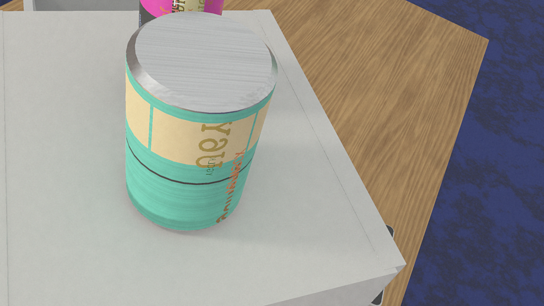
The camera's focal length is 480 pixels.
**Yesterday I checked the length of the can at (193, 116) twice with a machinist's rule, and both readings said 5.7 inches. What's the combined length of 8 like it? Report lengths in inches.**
45.6 inches.

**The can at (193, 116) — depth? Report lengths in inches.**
9.8 inches.

